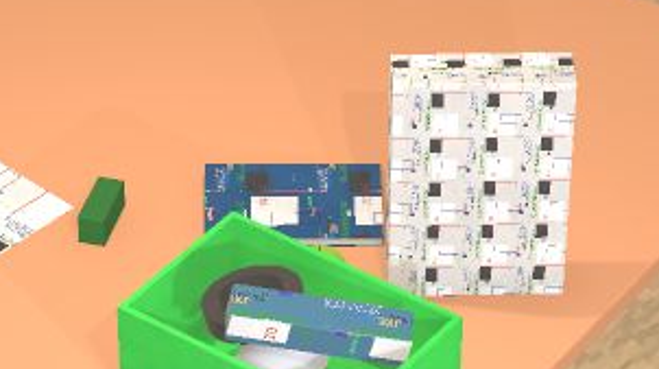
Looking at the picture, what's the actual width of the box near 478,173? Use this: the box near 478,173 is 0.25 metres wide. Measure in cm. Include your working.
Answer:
True span = 25.0 cm (given)
Answer: 25.0 cm
